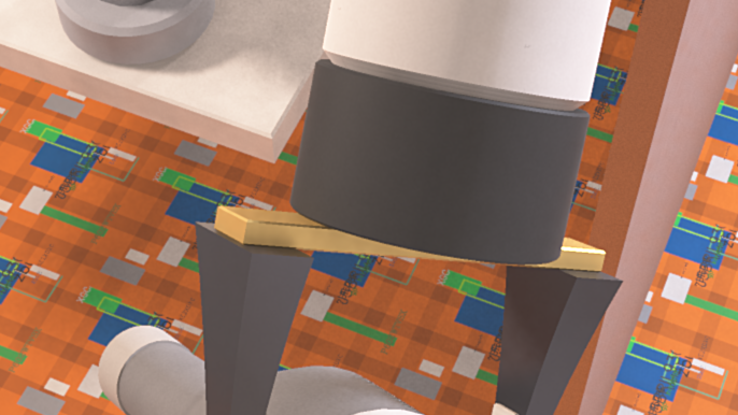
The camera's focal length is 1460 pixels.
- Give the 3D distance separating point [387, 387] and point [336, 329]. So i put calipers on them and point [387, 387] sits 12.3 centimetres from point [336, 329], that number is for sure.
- 12.3 centimetres.
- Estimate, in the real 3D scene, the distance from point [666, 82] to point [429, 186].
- 53.8 centimetres.
